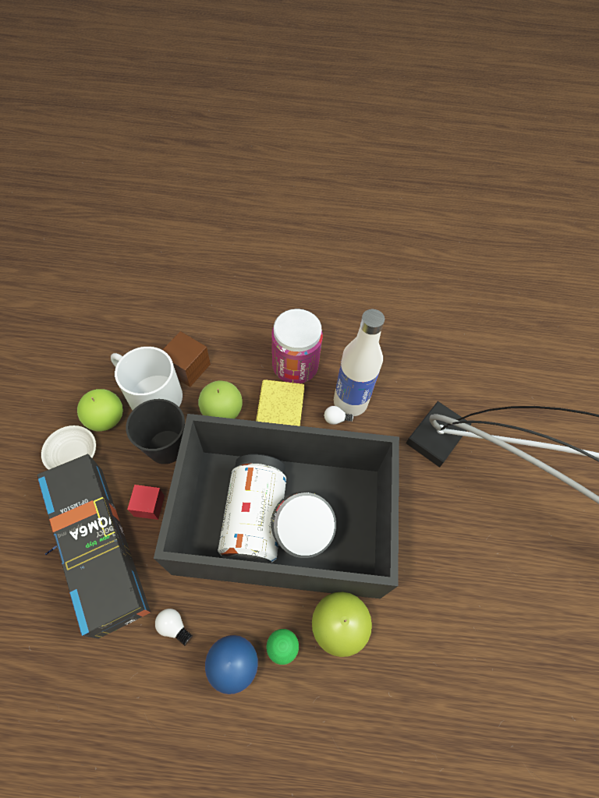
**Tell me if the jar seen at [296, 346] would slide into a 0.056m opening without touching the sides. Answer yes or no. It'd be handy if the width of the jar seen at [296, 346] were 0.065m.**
no

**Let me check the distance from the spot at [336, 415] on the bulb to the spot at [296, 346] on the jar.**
0.133m

